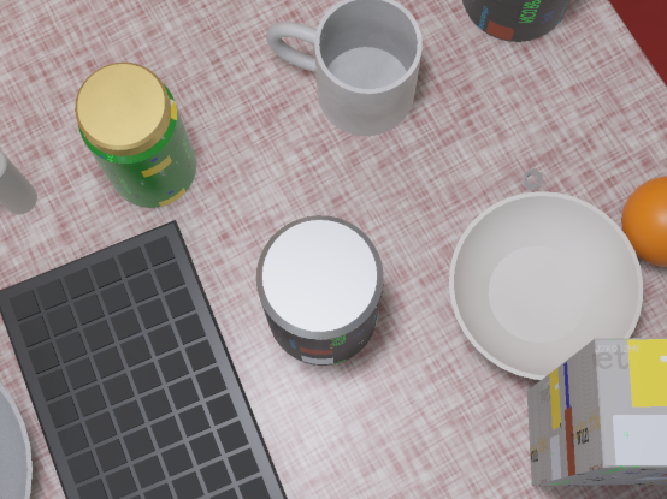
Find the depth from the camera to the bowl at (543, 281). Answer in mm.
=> 753 mm.
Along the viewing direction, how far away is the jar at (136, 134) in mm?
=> 658 mm.
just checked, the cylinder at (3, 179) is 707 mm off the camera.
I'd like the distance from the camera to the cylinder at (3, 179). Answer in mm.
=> 707 mm.
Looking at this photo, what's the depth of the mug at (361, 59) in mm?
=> 794 mm.
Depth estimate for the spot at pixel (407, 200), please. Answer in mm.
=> 773 mm.
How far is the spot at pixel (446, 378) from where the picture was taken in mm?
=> 742 mm.
